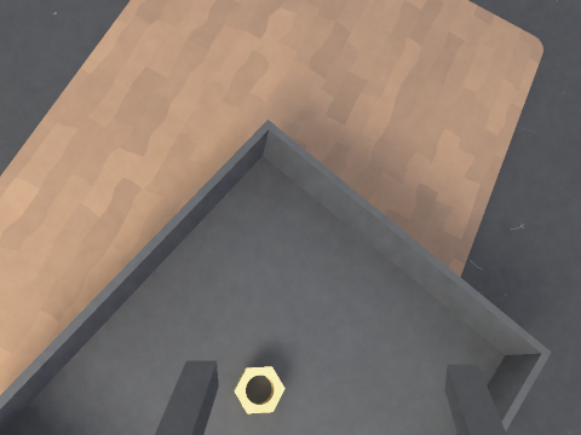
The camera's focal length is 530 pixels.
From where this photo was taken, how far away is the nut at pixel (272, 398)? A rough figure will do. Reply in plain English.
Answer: The camera sees the nut at pixel (272, 398) at a depth of 31 centimeters.
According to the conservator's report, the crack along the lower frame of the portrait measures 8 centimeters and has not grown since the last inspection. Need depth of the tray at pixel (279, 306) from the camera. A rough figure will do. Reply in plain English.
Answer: Seen from the camera, the tray at pixel (279, 306) lies at a depth of 34 centimeters.
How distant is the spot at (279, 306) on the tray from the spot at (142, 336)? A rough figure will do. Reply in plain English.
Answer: Measured in 3D, the distance from the spot at (279, 306) on the tray to the spot at (142, 336) is 8 centimeters.
